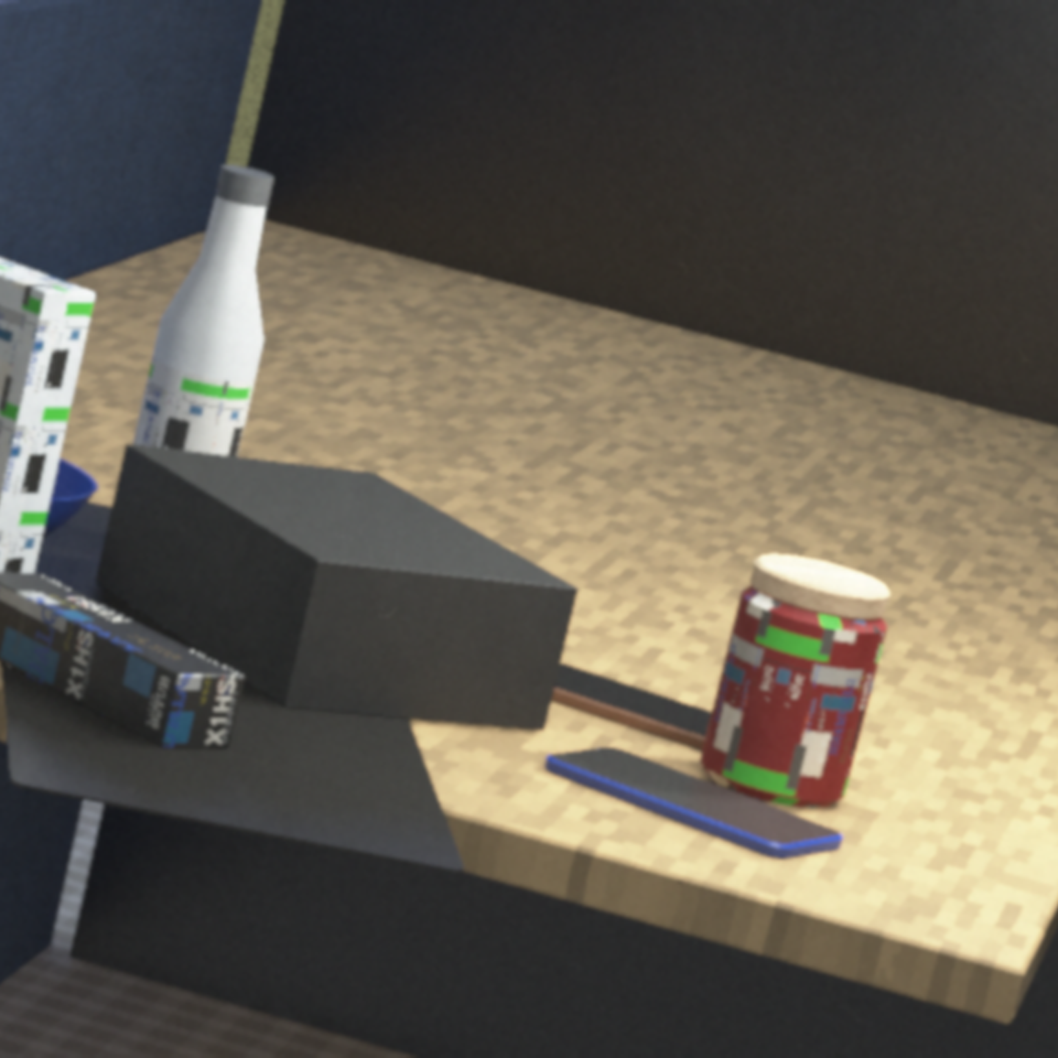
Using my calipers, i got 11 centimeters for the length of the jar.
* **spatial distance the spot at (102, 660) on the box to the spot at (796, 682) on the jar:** 32 centimeters
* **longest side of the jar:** 11 centimeters
